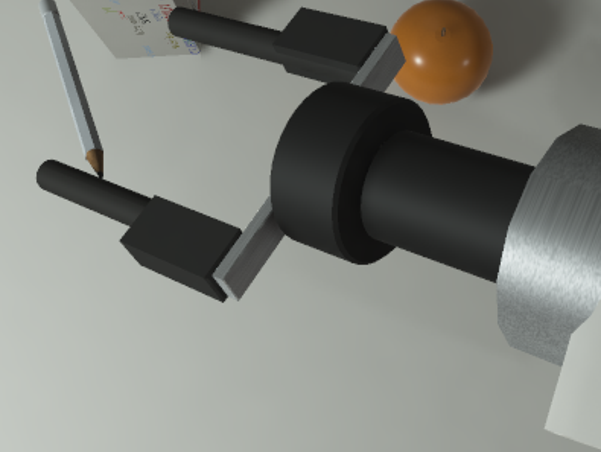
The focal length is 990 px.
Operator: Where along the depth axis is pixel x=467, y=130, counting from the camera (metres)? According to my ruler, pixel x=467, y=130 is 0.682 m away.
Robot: 0.682 m.
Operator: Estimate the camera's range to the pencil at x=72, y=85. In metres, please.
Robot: 0.477 m.
